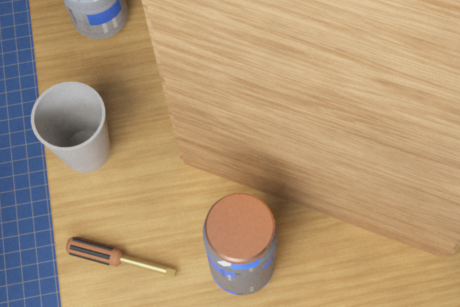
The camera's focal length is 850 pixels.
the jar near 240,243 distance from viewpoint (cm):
73.5
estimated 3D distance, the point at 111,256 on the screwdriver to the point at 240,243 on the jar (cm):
18.7
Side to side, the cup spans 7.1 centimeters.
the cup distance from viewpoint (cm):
92.3
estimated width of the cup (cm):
7.1
